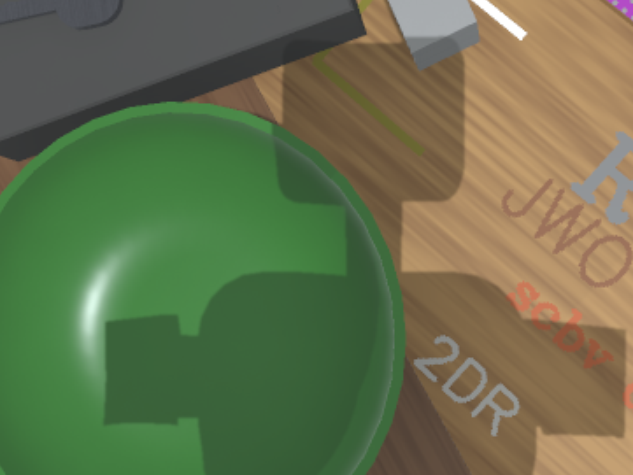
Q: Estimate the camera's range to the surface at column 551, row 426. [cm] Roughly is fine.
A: 28 cm
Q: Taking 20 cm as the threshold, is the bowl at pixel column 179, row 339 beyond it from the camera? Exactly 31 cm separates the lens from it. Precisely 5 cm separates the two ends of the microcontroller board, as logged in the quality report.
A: Yep
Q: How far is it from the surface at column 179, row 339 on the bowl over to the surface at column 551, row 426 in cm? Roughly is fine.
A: 12 cm
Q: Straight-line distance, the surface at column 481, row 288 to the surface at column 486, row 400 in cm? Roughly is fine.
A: 3 cm
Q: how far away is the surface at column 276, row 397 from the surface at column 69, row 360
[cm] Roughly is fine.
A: 7 cm
